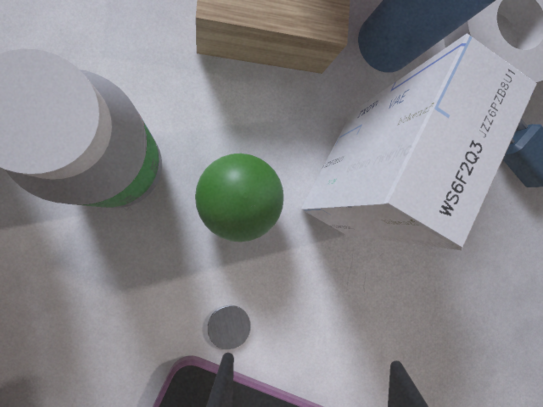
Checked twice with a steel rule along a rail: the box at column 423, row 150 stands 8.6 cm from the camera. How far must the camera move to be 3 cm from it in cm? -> 5.6 cm
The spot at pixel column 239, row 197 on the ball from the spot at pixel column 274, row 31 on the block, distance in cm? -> 6 cm
